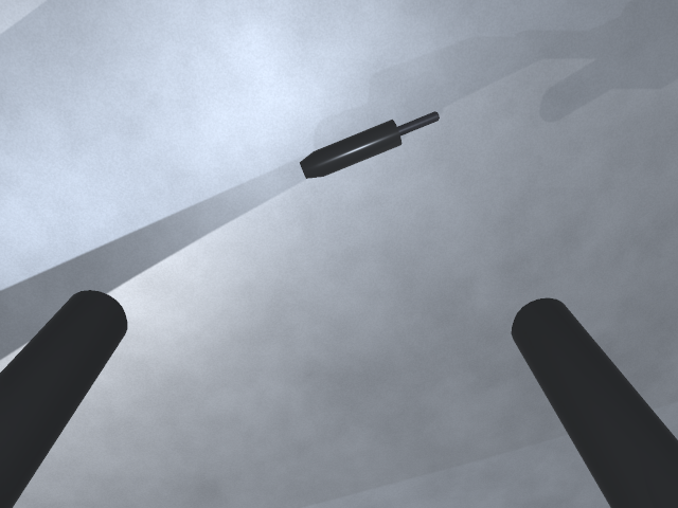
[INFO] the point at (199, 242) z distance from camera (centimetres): 18.8
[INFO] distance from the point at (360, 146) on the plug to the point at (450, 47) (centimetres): 5.3
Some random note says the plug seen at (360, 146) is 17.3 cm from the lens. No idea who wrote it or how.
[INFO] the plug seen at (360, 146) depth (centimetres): 17
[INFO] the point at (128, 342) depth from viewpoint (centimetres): 20.2
